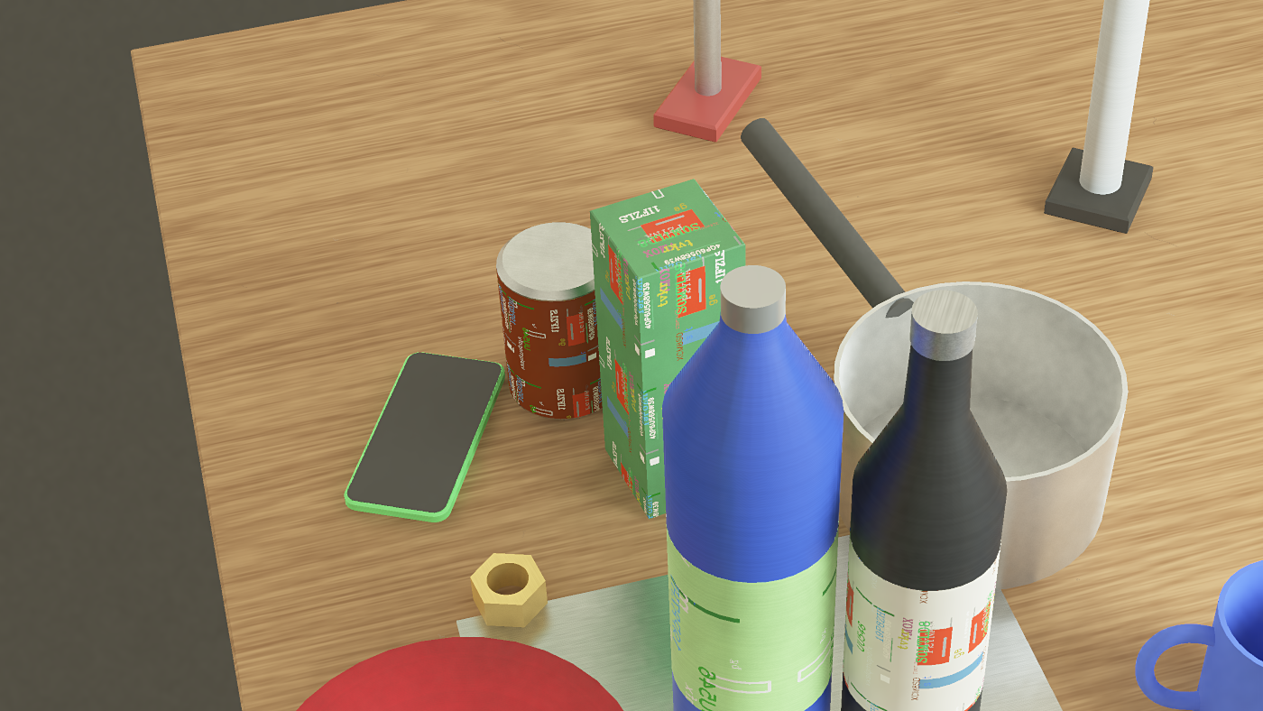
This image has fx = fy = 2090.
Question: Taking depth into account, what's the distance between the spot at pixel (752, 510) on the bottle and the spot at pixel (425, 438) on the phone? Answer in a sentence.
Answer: It's about 37.8 cm.

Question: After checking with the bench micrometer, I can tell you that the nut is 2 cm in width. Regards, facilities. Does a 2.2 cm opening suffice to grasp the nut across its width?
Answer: yes

